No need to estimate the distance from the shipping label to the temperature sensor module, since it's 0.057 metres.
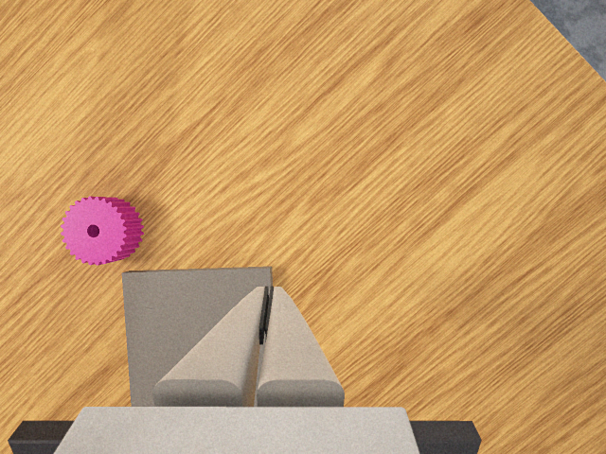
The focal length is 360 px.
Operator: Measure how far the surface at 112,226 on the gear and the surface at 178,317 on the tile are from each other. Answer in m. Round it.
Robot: 0.06 metres.
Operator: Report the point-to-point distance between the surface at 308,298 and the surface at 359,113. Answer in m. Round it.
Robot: 0.11 metres.
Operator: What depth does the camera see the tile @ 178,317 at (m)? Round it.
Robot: 0.2 metres.
